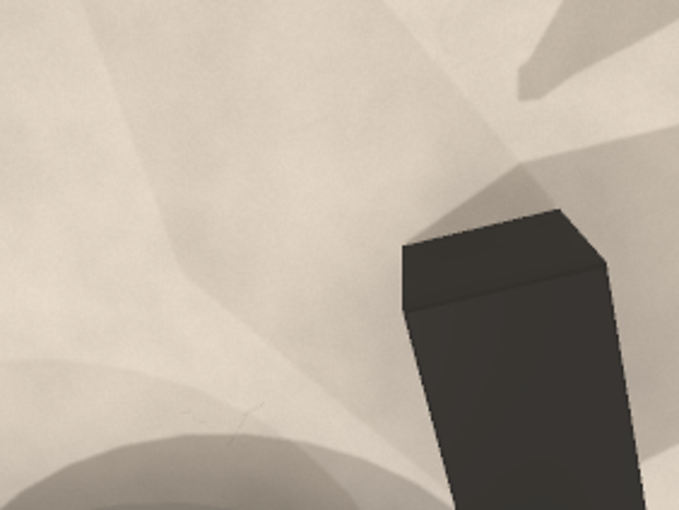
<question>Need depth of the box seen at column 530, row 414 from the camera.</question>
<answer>16.8 centimeters</answer>
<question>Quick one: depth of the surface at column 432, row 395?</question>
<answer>16.8 centimeters</answer>
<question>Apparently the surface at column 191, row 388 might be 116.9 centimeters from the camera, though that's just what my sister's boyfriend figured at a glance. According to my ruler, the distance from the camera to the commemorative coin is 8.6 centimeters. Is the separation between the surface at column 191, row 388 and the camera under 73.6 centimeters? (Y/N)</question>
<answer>Y</answer>
